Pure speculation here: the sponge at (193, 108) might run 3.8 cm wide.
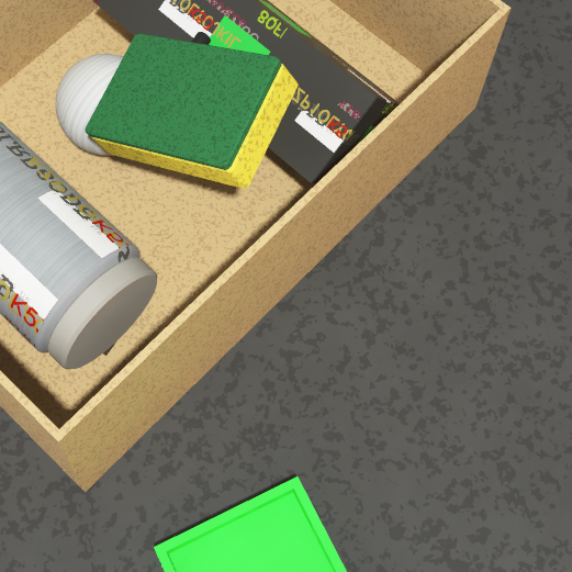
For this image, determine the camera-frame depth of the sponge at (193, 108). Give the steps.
Real size ≈ 7.8 cm
Edge pixels: (174, 170), (207, 45)
Size in pixels = √((207 − 174)² + (170 − 45)²) = 129 px
Focal length ≈ 1180 px
Distance from the camera = focal length × real size ÷ size in pixels = 1180 × 7.8 ÷ 129 = 71.3 cm
